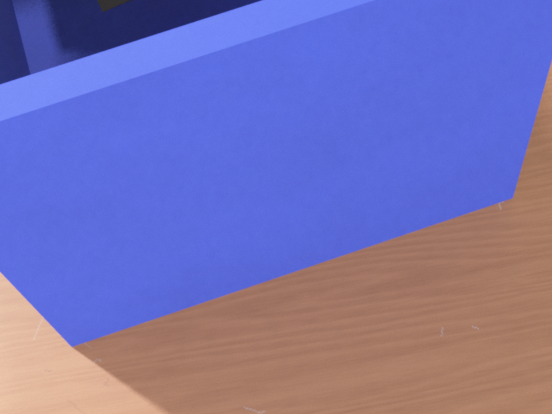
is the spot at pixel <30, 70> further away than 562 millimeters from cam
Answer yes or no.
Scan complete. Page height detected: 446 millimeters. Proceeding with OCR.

No

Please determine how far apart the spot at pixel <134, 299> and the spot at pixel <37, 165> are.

About 116 millimeters

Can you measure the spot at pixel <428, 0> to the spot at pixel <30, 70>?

About 256 millimeters

